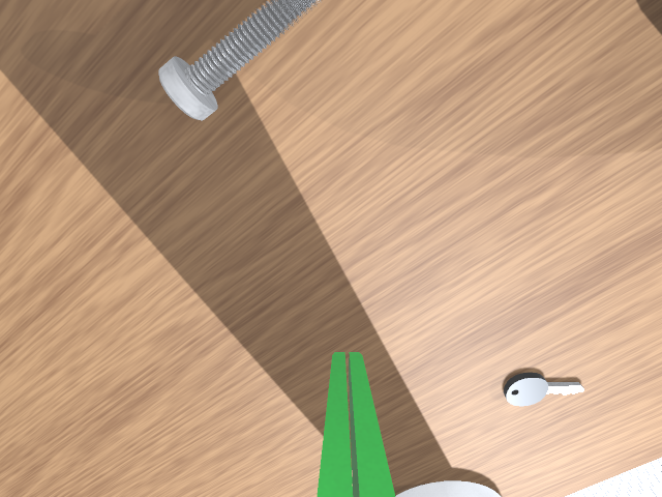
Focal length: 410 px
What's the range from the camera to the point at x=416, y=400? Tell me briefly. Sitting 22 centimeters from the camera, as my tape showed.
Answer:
Using the given value, 22 centimeters.
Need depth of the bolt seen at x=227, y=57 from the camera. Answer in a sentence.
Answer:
It's 12.1 centimeters away.
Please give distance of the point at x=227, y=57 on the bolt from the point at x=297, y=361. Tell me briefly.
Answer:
Straight line: 14 centimeters.
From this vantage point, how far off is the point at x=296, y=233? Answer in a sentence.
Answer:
The depth is 16.6 centimeters.
